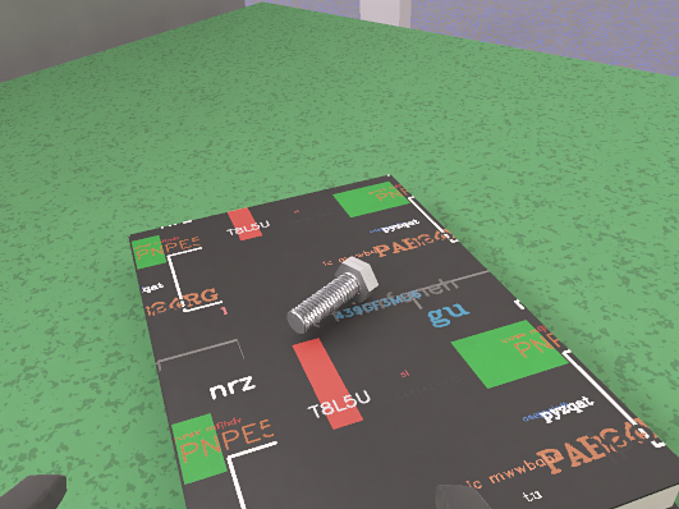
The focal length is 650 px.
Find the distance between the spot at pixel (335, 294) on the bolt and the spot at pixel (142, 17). around 56 cm
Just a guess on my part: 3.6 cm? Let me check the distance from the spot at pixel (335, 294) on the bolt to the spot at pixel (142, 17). around 56 cm
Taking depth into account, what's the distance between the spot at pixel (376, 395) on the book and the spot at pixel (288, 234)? around 10.7 cm
